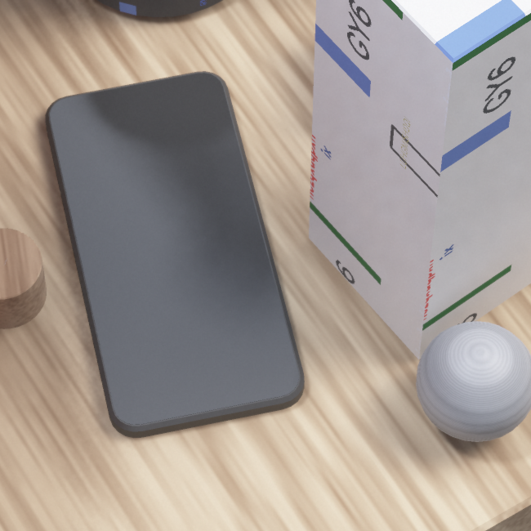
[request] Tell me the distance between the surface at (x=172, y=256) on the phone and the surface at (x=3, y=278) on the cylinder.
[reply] about 2.6 inches
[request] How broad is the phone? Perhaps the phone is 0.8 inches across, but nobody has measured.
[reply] about 2.8 inches
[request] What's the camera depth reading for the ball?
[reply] about 34.1 inches
